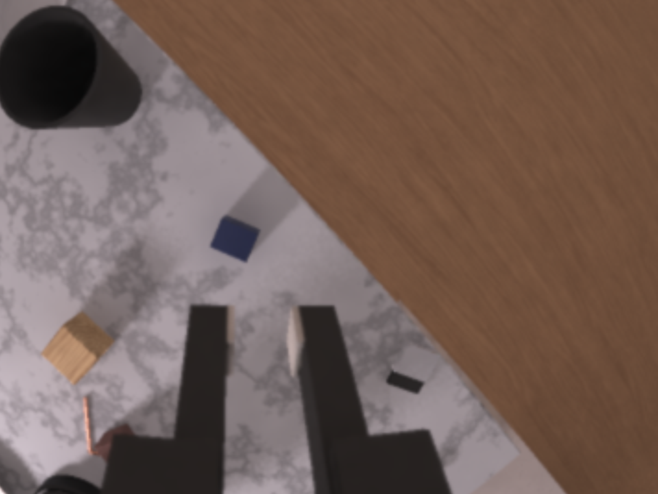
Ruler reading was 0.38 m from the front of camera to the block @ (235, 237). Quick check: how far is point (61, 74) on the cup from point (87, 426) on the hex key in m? I get 0.38 m.
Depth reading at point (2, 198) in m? That's 0.38 m.
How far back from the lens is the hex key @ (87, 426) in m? 0.43 m.
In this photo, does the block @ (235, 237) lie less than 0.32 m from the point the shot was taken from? no
